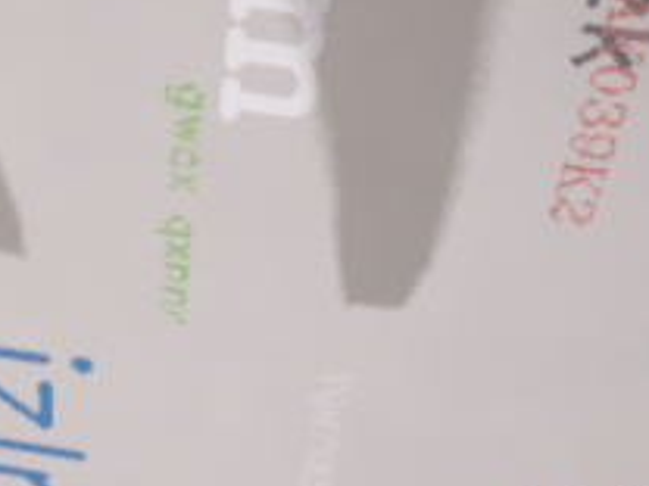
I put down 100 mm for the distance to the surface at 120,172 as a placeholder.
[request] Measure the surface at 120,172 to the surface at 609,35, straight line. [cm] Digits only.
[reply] 4.8
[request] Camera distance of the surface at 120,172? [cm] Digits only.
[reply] 13.9
